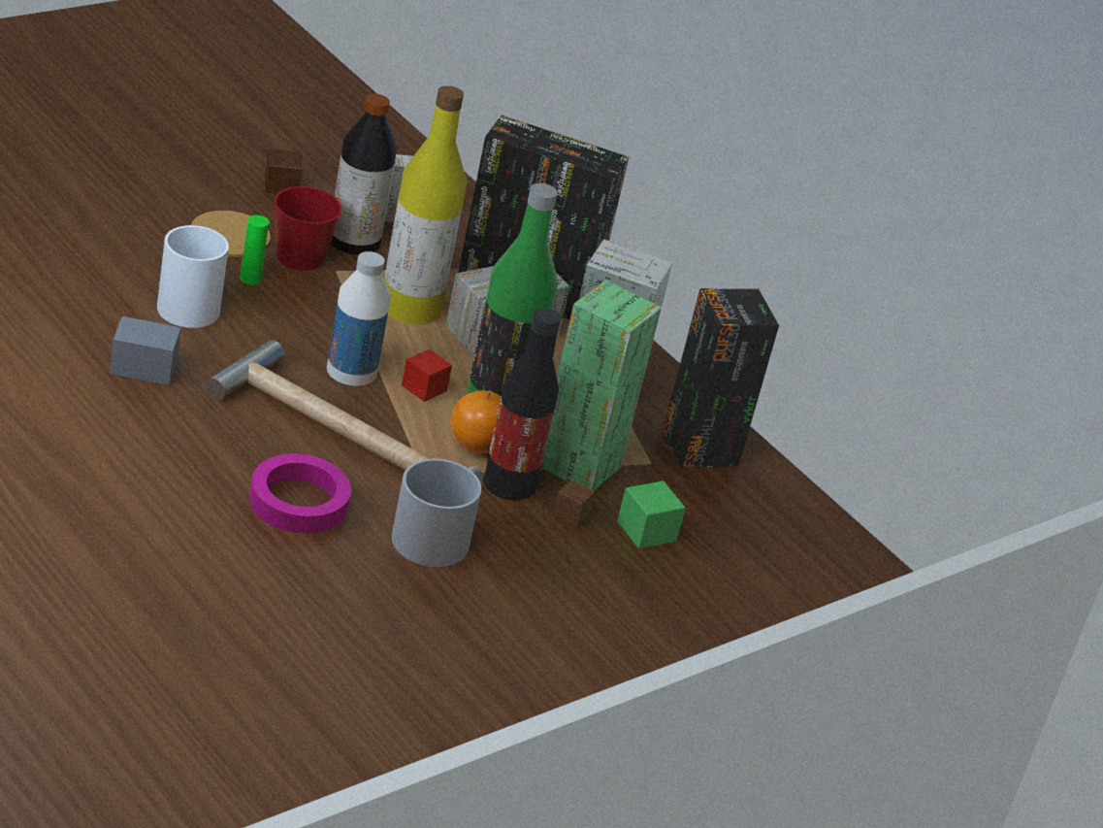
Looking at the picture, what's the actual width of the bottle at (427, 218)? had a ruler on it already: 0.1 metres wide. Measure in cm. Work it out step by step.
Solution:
Actual size = 10.0 cm (your figure)
Answer: 10.0 cm
